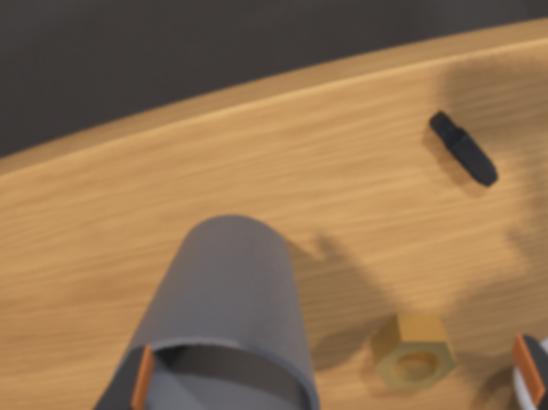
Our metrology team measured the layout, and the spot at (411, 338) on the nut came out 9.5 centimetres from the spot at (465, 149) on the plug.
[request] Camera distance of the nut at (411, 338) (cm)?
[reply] 24 centimetres from the camera.
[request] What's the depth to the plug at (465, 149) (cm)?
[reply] That's 19.5 centimetres.
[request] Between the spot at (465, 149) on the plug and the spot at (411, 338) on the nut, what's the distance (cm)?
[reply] The stated value is 9.5 centimetres.
